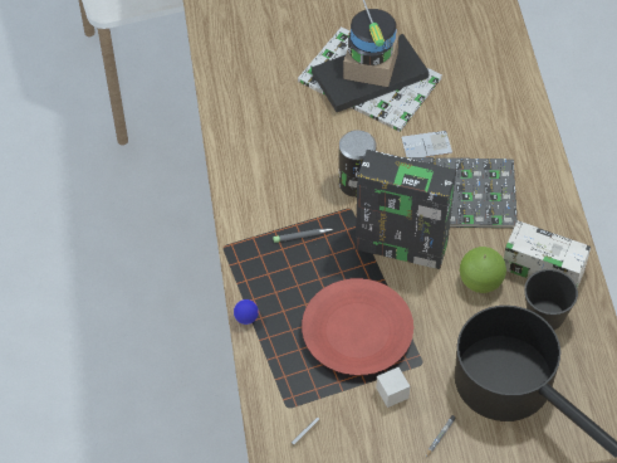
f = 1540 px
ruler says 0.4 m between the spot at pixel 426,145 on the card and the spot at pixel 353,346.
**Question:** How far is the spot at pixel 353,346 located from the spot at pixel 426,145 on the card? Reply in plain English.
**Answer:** It comes to 0.4 m.

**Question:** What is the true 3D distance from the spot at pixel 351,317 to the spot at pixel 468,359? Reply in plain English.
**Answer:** 0.2 m

